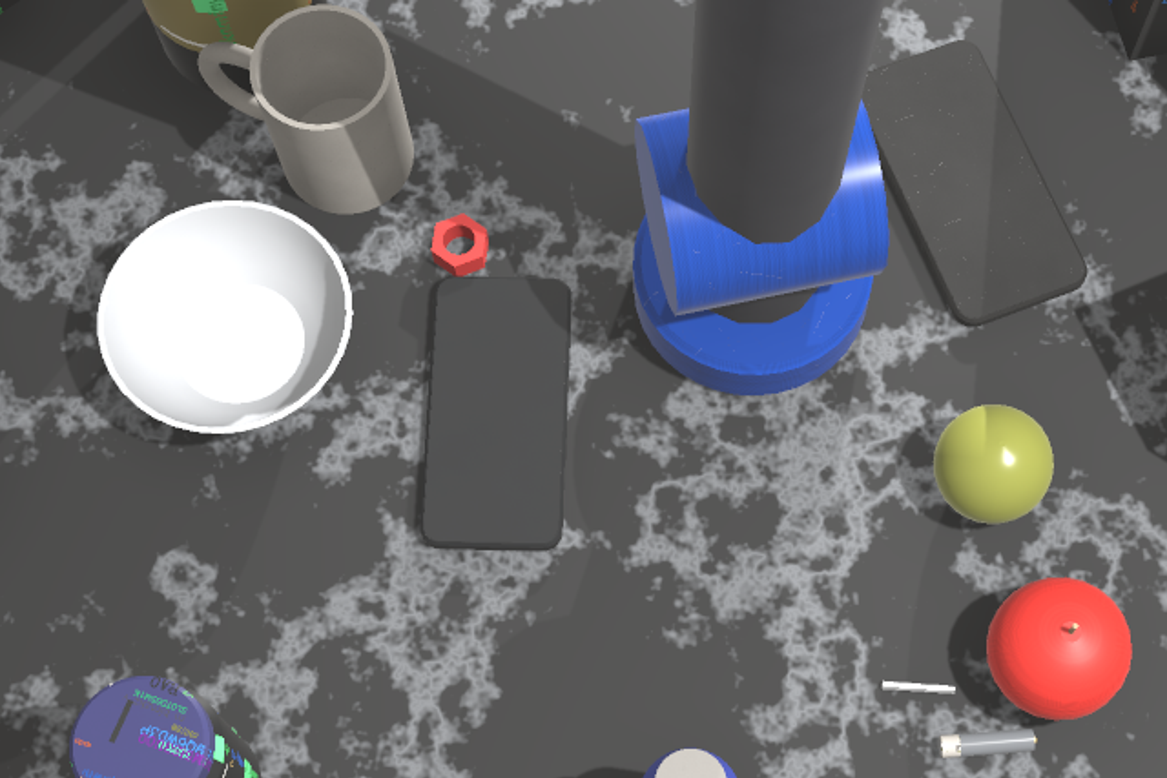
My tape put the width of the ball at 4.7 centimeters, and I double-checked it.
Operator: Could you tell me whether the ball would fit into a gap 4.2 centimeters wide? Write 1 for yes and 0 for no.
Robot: 0
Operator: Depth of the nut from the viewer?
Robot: 87.7 centimeters
